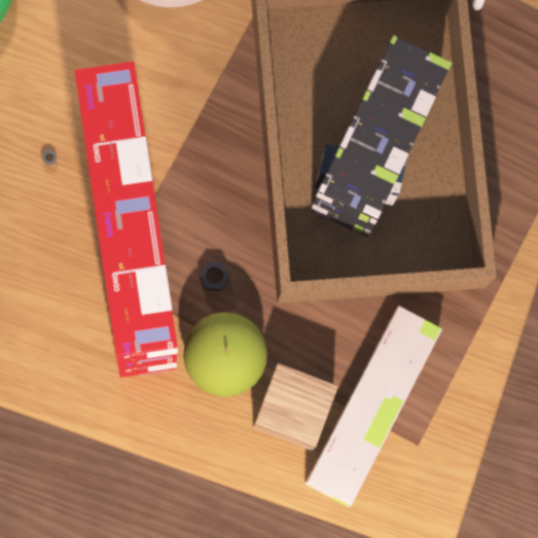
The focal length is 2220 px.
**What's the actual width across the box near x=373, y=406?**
0.05 meters

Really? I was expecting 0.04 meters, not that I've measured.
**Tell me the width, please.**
0.05 meters

